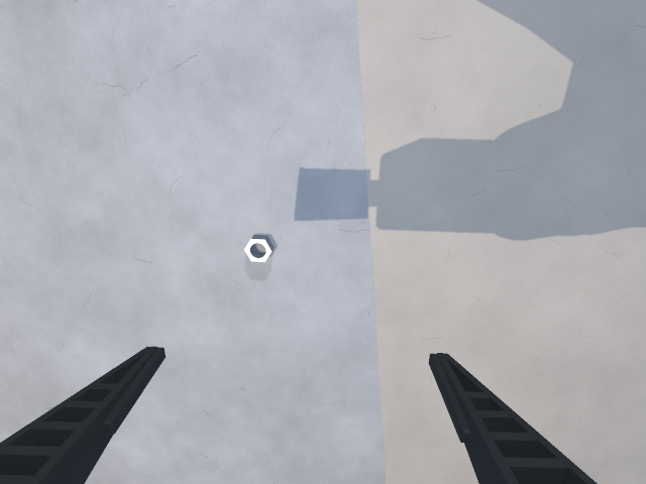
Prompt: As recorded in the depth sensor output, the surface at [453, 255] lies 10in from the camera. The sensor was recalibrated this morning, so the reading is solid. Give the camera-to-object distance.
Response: 10in

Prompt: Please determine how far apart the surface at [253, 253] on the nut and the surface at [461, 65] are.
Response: 7.1in

